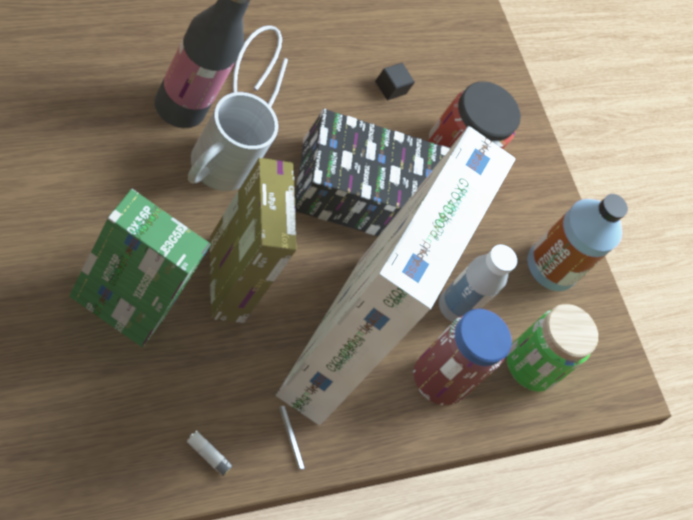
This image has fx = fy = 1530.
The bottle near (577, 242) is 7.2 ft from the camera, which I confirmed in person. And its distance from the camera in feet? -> 7.2 ft
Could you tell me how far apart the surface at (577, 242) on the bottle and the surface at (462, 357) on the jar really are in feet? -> around 1 ft
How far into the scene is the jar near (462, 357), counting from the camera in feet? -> around 6.6 ft
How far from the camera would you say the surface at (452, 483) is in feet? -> around 10.6 ft
